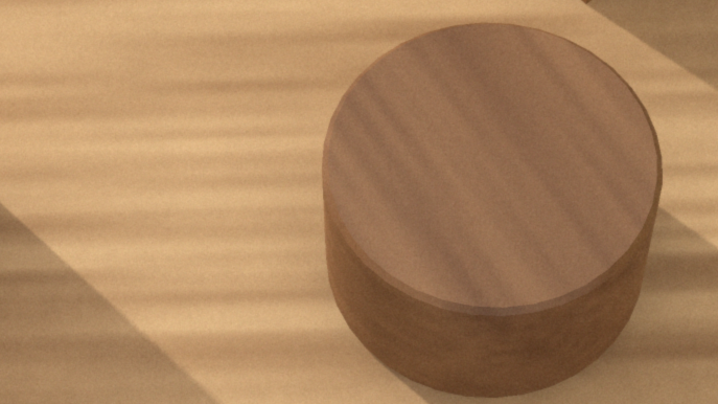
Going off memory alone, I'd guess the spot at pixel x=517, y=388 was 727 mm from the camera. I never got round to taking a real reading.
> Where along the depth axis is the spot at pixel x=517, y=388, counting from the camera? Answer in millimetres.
About 290 mm.
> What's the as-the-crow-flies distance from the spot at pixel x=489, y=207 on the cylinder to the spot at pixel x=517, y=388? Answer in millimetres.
About 27 mm.
